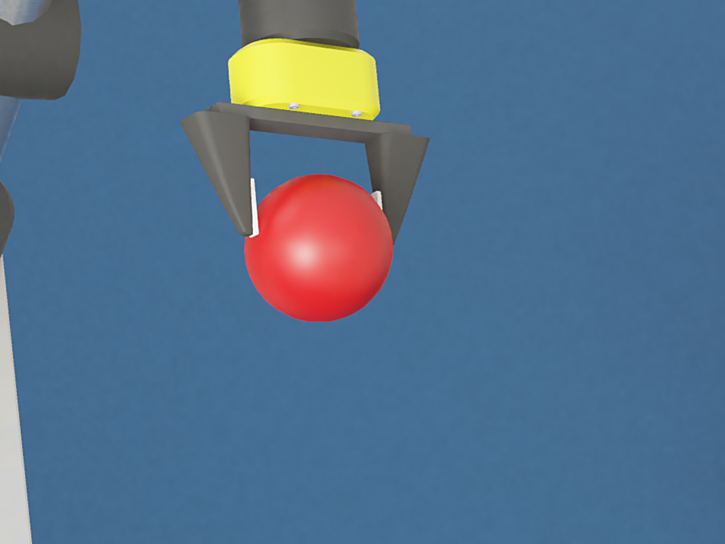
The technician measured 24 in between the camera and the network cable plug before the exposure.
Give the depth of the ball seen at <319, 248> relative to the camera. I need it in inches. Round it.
The depth is 43 in.
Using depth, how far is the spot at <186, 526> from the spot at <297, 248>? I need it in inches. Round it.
It comes to 58 in.
